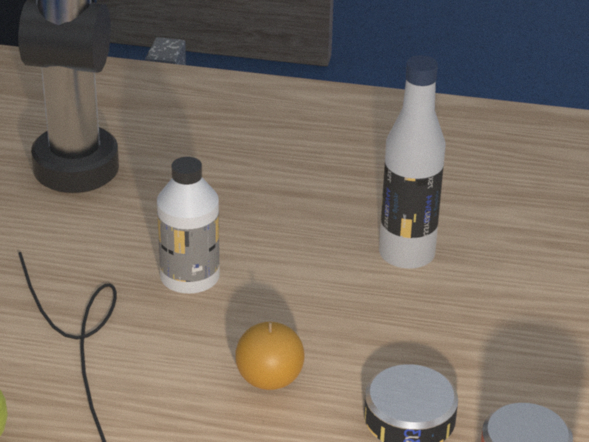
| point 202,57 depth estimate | 3.4 m |
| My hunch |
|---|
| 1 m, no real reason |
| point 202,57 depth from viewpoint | 3.4 m |
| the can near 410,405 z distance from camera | 1.4 m |
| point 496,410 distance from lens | 1.3 m |
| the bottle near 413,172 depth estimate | 1.5 m |
